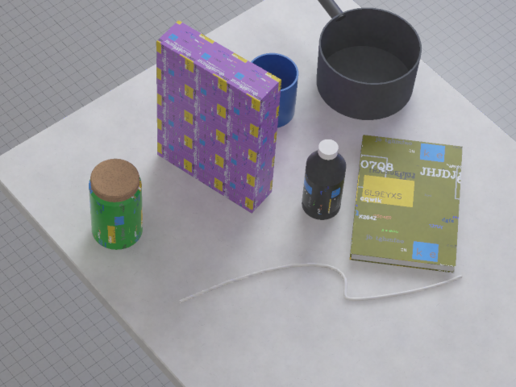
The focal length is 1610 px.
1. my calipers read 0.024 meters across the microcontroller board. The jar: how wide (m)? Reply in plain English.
roughly 0.08 meters
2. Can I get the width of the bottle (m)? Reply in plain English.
0.06 meters wide.
